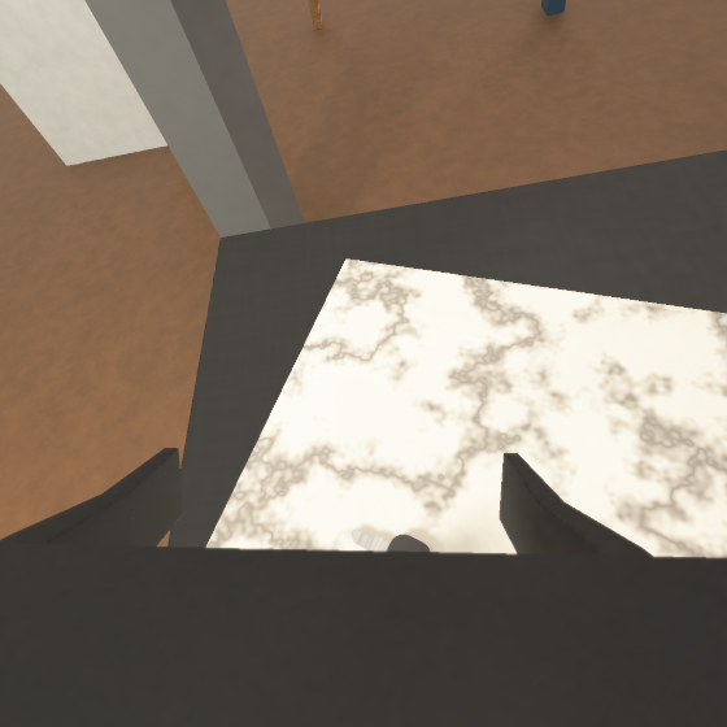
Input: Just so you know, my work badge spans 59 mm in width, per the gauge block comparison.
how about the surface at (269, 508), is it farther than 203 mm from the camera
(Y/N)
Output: Y
